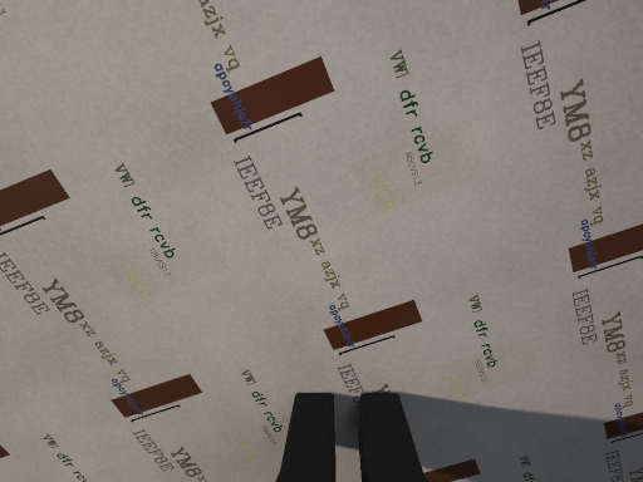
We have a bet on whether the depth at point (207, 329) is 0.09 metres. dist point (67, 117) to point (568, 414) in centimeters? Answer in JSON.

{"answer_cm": 12.2}

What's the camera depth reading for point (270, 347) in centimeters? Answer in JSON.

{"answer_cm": 11.4}

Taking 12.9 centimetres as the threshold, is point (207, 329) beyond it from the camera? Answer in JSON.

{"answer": false}

